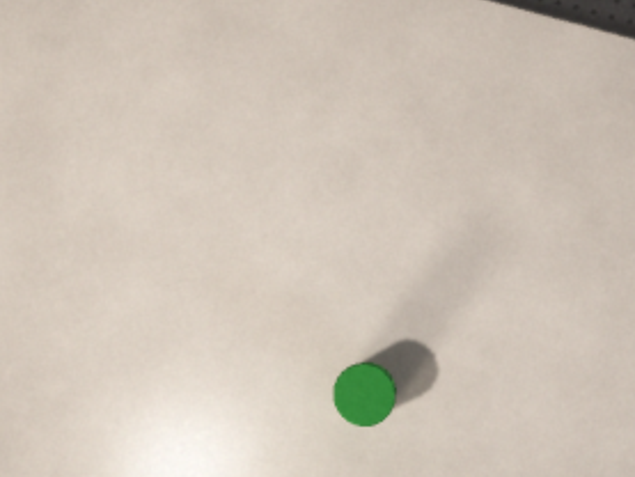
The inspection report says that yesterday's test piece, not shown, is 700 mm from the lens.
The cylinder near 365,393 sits 368 mm from the camera.
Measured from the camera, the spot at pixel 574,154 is 435 mm away.
